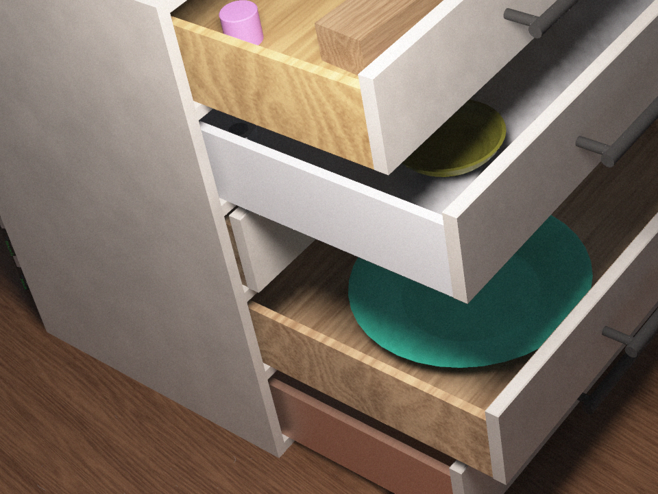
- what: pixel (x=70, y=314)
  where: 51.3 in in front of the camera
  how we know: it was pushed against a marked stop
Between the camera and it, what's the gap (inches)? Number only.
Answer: 51.3
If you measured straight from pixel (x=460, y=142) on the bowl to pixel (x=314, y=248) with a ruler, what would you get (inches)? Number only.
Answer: 9.7
